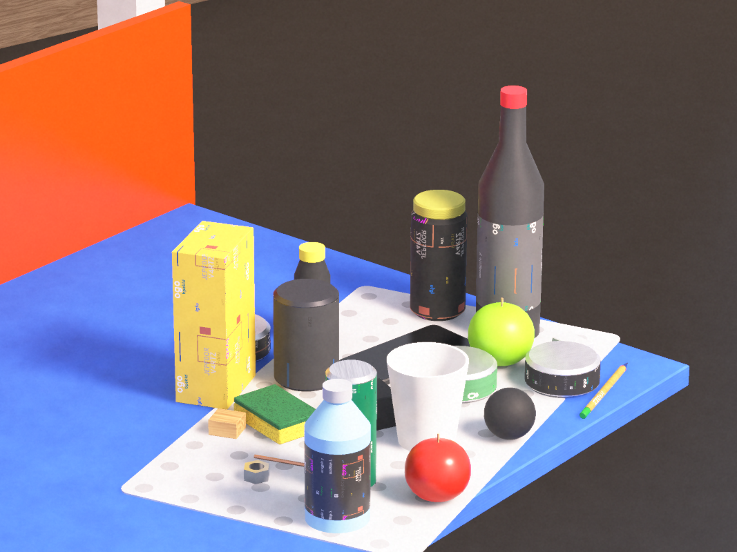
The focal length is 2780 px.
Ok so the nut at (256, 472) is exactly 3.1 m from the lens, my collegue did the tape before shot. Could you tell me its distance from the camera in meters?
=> 3.1 m
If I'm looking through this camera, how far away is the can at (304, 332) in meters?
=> roughly 3.3 m
